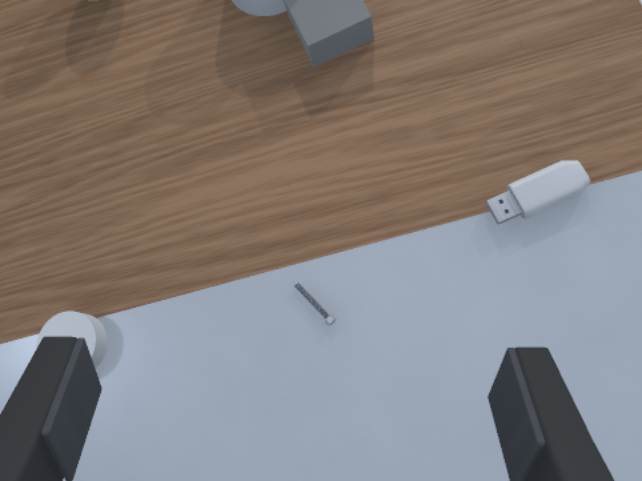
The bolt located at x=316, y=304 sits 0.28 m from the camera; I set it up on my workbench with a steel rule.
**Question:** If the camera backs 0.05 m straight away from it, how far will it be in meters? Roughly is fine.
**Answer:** 0.33

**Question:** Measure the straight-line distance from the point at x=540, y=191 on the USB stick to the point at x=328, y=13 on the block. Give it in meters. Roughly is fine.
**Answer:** 0.14

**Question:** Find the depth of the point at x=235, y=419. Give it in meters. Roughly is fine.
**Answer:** 0.28

